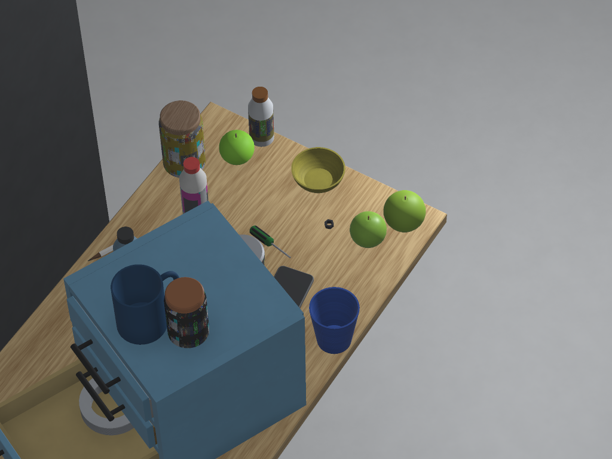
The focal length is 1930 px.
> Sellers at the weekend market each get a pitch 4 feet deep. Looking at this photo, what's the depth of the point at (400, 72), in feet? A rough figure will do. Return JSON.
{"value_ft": 16}
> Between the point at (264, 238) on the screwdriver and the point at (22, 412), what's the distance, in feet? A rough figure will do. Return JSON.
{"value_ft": 2}
